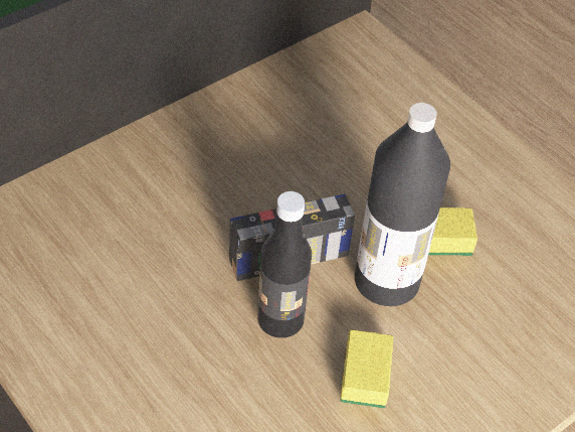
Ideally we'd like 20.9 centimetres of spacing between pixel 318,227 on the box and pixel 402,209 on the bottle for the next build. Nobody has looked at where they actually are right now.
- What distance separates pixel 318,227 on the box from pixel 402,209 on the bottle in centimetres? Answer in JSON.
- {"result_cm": 15.9}
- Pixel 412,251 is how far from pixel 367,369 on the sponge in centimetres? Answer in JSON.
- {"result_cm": 15.3}
